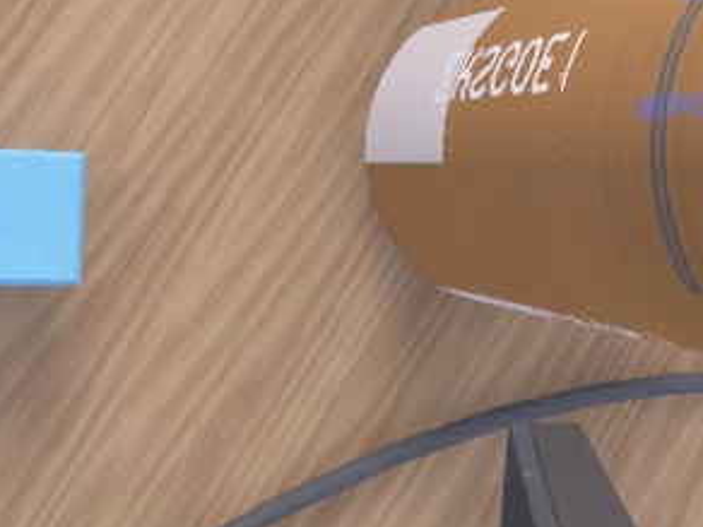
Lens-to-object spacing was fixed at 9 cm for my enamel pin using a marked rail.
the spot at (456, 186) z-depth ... 21 cm
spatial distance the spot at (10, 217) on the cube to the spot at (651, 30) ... 11 cm
